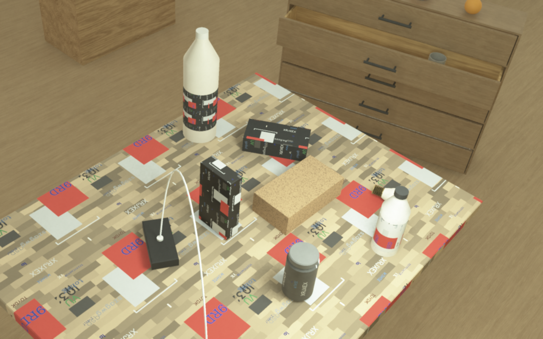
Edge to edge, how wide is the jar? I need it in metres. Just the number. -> 0.06
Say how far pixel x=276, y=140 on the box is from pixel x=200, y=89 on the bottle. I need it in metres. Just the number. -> 0.24
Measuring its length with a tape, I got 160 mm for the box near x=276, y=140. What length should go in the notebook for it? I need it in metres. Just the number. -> 0.16
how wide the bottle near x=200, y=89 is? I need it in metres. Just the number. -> 0.08
